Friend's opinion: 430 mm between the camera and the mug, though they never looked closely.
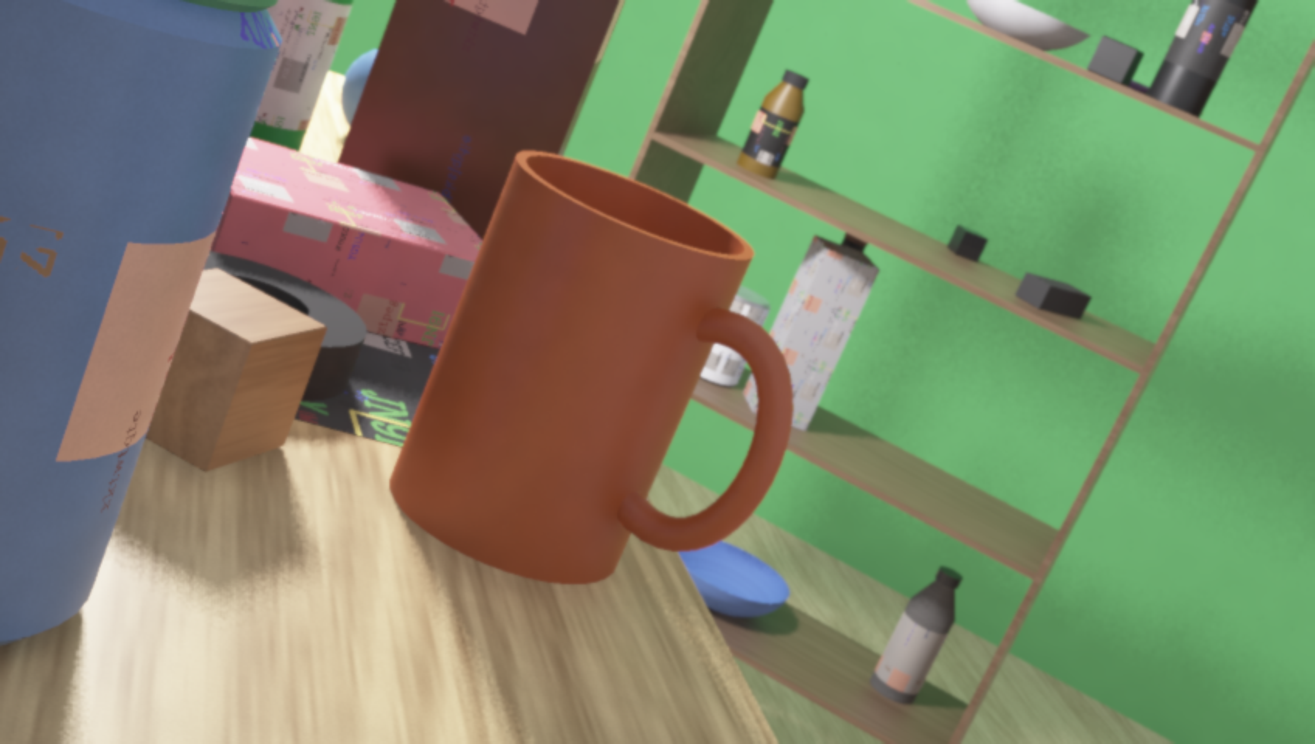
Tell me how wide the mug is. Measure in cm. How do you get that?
Distance from the camera: about 45.4 cm
Edge pixels: (448, 328), (781, 459)
Size in pixels = sqrt((781 - 448)^2 + (459 - 328)^2) = 358 px
Focal length: about 1650 px
Physical size = distance from the camera * size in pixels / focal length = 45.4 * 358 / 1650 = 9.9 cm
